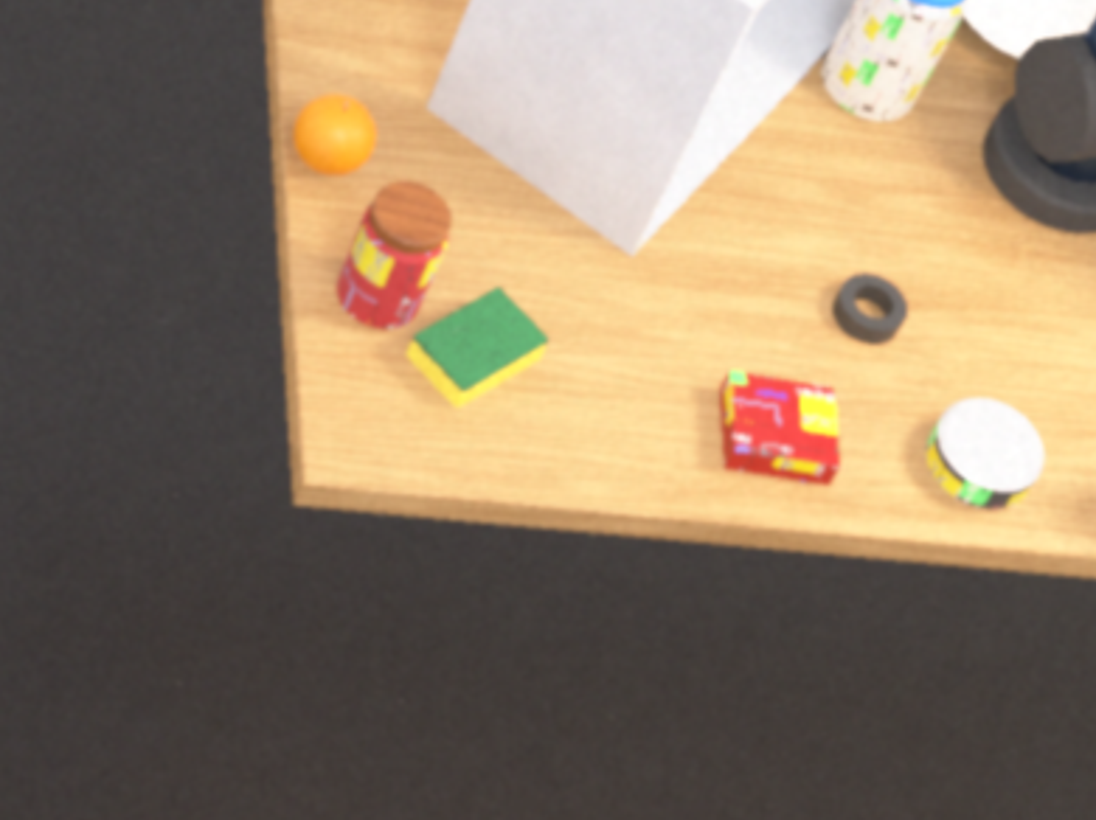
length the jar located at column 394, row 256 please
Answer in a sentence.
The span of the jar located at column 394, row 256 along its longest direction is 0.4 feet.
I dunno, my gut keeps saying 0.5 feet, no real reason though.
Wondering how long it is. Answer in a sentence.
The true length of the jar located at column 394, row 256, not its pixel size, is 0.4 feet.
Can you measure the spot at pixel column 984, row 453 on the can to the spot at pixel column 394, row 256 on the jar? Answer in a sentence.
The spot at pixel column 984, row 453 on the can and the spot at pixel column 394, row 256 on the jar are 1.6 feet apart.
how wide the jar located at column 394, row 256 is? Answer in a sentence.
Measured across, the jar located at column 394, row 256 comes to 0.2 feet.
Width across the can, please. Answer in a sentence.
For the can, the width is 0.3 feet.
